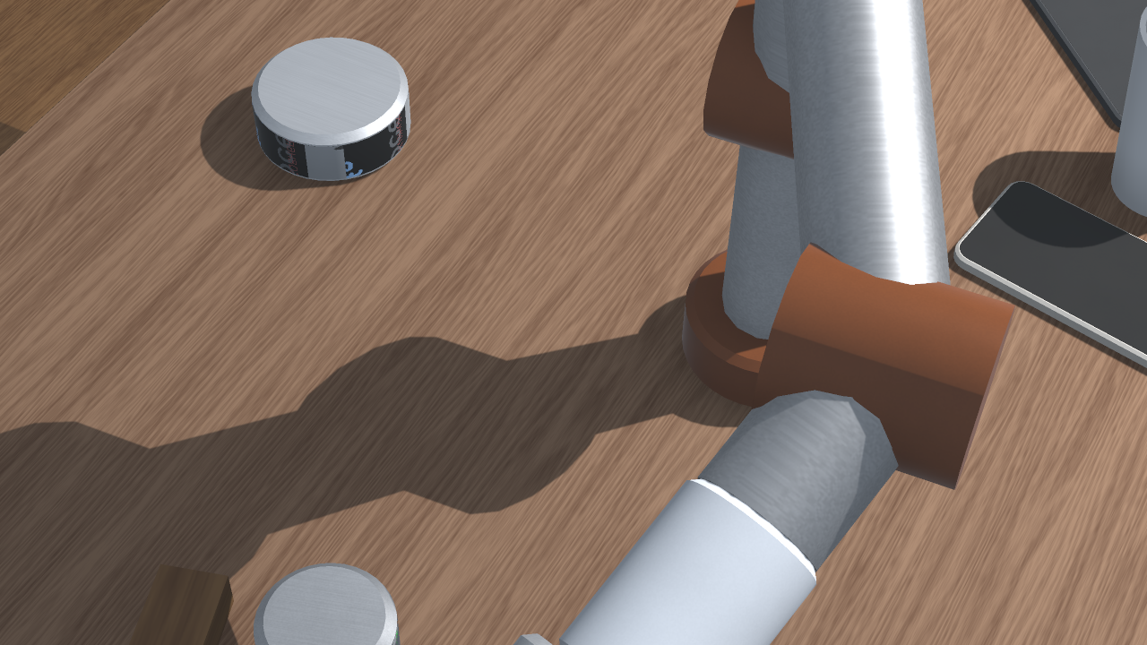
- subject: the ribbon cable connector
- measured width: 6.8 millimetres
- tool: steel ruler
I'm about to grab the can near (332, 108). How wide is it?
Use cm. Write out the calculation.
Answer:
Distance ≈ 101.3 cm
Edges: (254, 116), (409, 102)
Span in pixels = √((409 − 254)² + (116 − 102)²) = 156 px
Focal length ≈ 1880 px
Physical span = distance × span in pixels ÷ focal length = 101.3 × 156 ÷ 1880 = 8.4 cm
